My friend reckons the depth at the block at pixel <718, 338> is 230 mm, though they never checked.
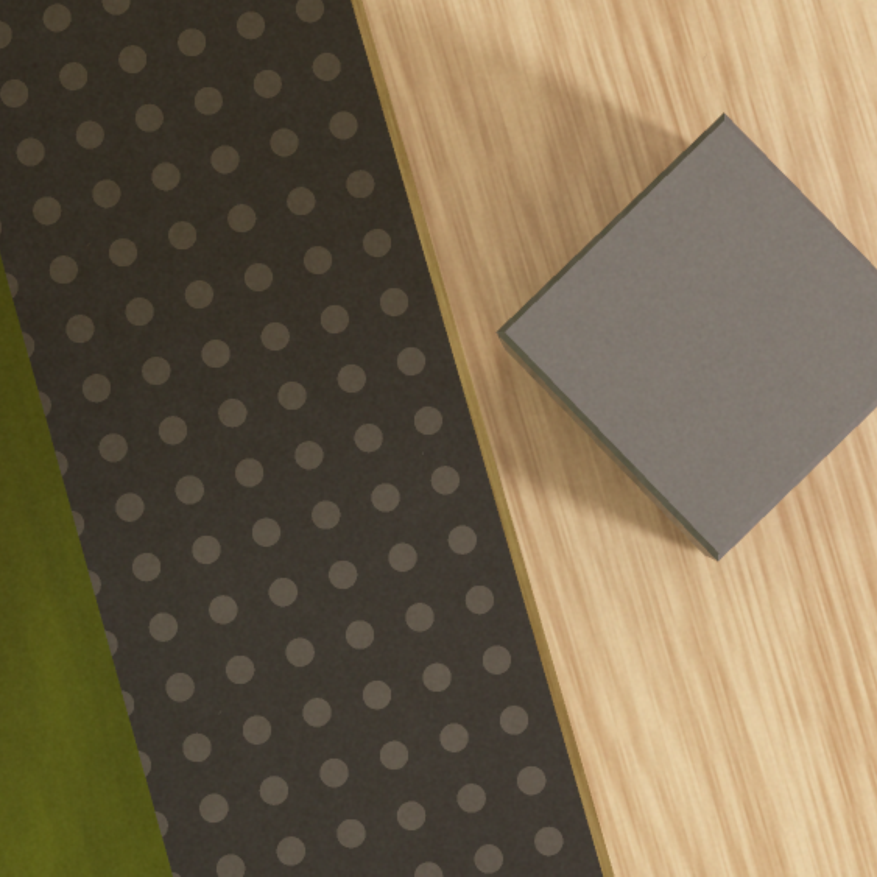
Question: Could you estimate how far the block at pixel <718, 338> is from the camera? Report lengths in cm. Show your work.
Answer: True span ~ 5.2 cm
Edges: (603, 450), (834, 226)
Apparent span = sqrt((834 - 603)**2 + (450 - 226)**2) = 322 px
Focal length ~ 2720 px
Depth = focal length * true span / apparent span = 2720 * 5.2 / 322 = 43.9 cm
